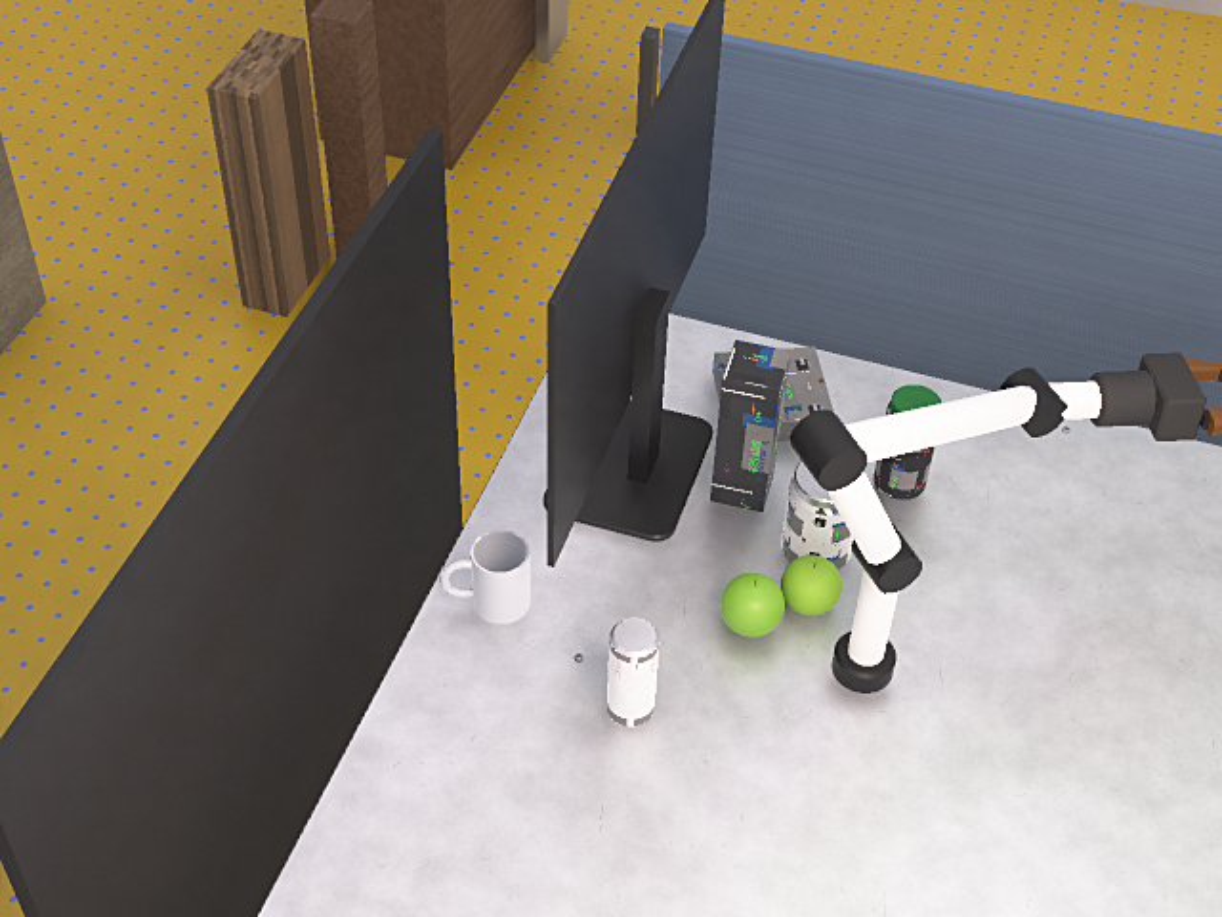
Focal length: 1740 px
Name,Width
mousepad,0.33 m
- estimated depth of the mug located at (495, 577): 2 m
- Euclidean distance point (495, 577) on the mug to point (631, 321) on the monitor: 0.3 m
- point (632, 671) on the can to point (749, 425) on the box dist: 0.4 m
